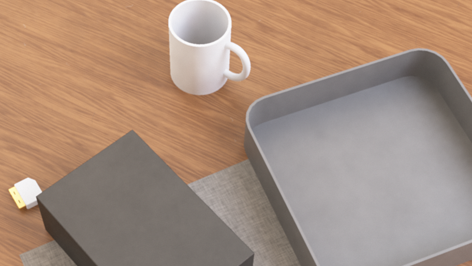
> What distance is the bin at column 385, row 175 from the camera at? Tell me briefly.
Depth: 119.1cm.
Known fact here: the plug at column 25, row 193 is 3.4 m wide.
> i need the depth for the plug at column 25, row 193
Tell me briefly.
115.3cm or so.
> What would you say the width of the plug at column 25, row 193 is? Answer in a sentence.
About 3.4cm, going by the photo. Is 3.4 m a typo?
